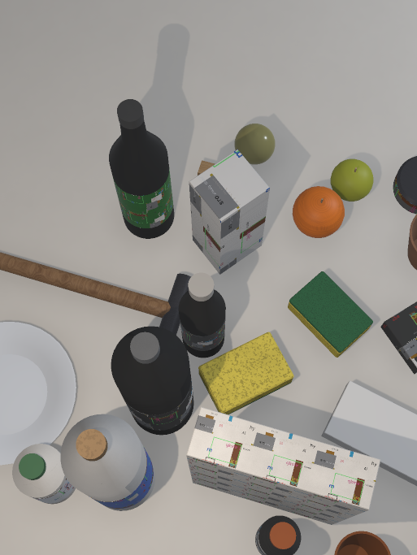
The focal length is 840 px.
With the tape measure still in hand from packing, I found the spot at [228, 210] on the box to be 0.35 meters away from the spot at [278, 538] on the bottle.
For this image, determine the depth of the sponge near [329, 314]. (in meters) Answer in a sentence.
Seen from the camera, the sponge near [329, 314] lies at a depth of 1.036 meters.

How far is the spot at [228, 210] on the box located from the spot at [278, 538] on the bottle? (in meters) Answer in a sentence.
The spot at [228, 210] on the box and the spot at [278, 538] on the bottle are 0.35 meters apart.

